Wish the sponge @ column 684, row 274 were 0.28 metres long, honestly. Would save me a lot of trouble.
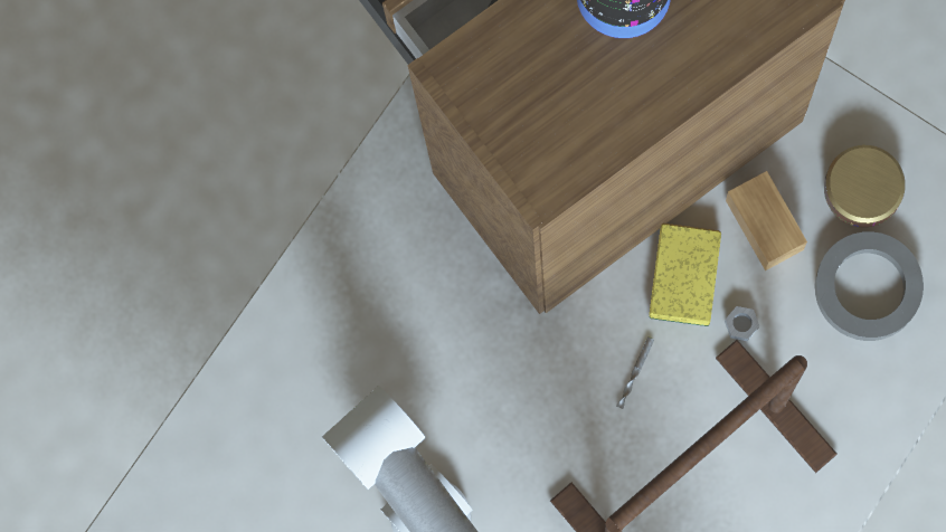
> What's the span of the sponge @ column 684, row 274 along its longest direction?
Approximately 0.1 metres
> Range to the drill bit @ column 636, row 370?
Approximately 3.03 metres
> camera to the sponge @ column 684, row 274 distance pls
Approximately 3.04 metres
